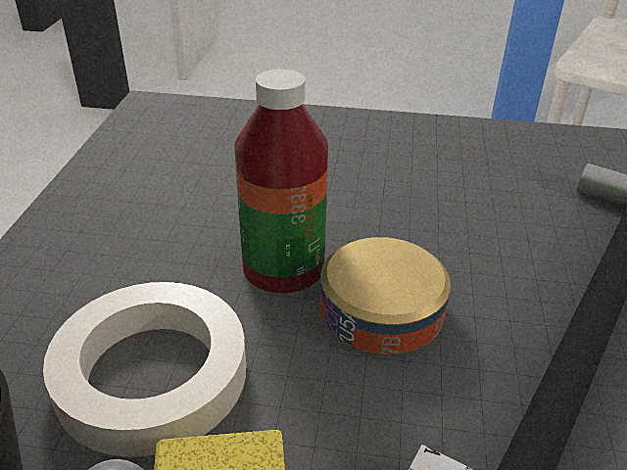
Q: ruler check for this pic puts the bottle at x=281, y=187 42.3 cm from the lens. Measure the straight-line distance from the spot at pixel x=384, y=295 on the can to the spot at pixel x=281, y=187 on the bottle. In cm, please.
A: 10 cm
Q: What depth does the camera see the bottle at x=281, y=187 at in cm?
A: 42.3 cm
